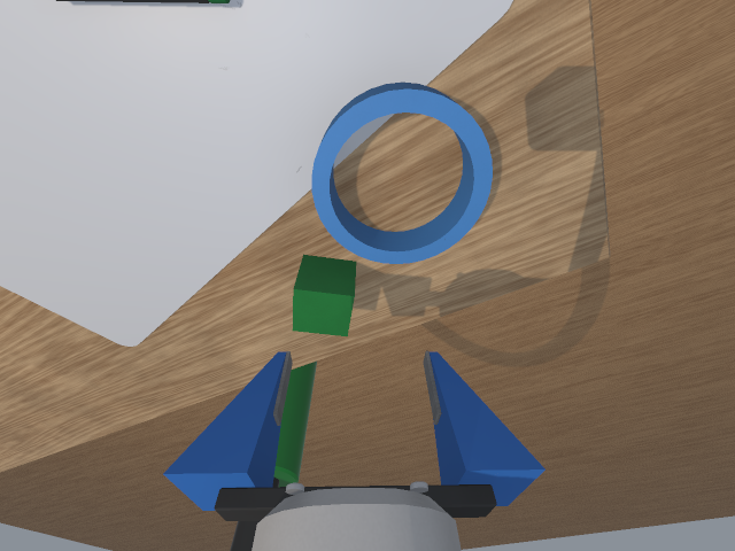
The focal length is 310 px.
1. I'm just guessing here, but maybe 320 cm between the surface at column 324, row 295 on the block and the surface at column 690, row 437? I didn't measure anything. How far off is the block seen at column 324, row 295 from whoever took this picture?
19.5 cm
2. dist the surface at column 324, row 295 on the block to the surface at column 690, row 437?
270.5 cm
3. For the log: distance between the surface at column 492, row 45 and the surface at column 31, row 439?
62.3 cm
